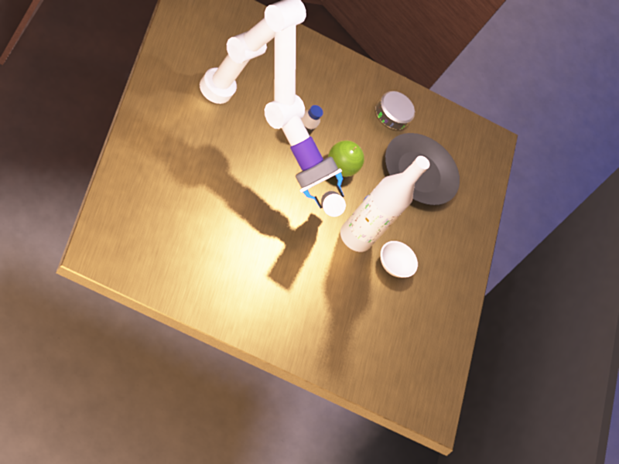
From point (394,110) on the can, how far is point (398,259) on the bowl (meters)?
0.37 m
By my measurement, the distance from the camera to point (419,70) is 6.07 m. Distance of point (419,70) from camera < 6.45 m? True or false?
true
